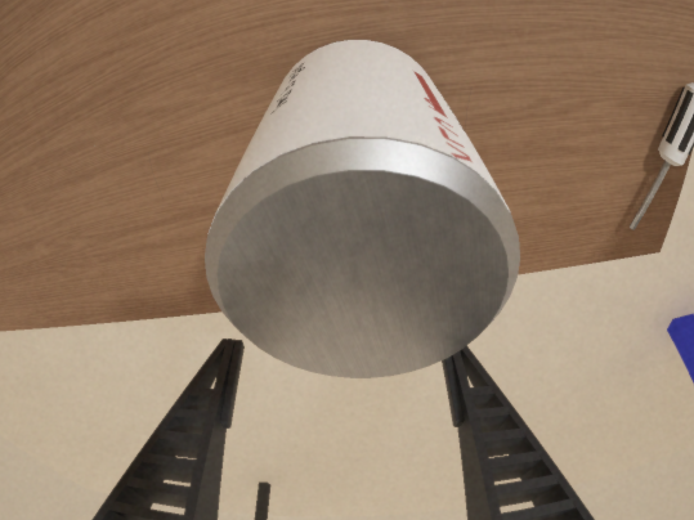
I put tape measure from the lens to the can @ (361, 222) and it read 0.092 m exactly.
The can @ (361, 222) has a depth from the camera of 0.092 m.
